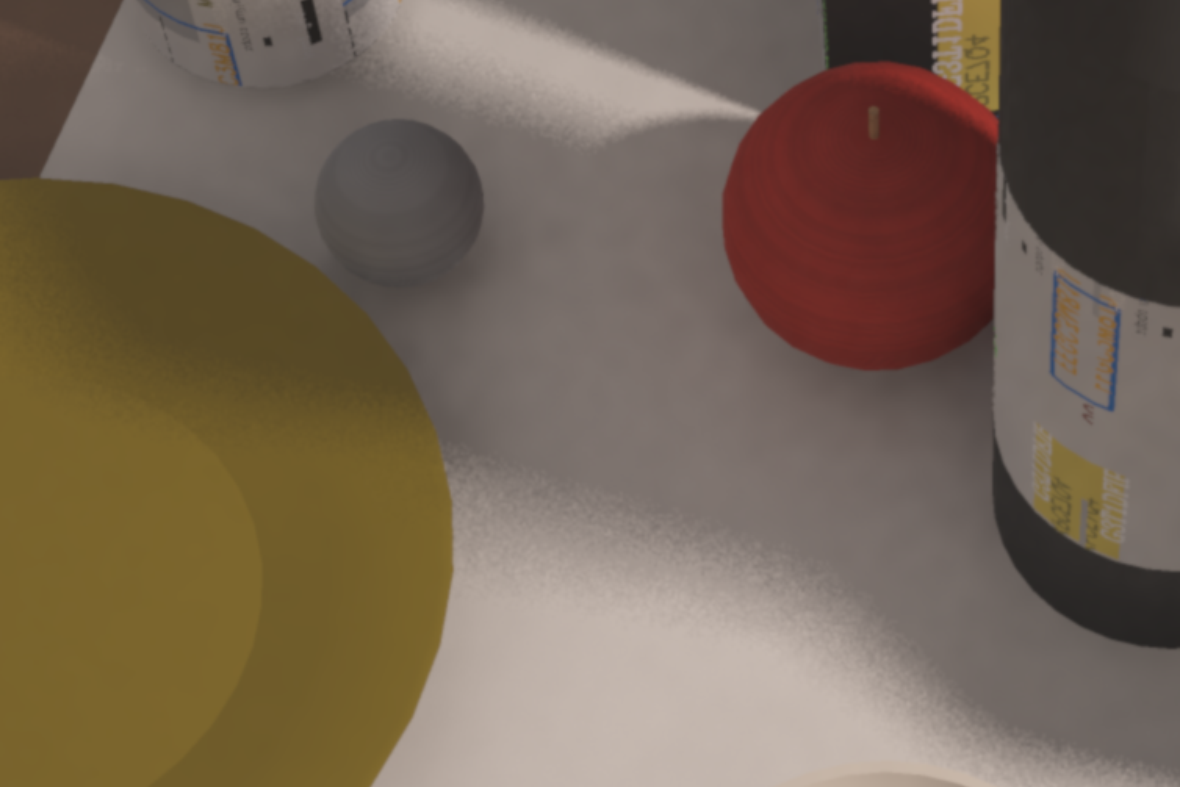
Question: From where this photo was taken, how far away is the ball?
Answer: Estimated at 96.7 cm.

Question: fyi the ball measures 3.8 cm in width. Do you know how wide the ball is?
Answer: The stated value is 3.8 cm.

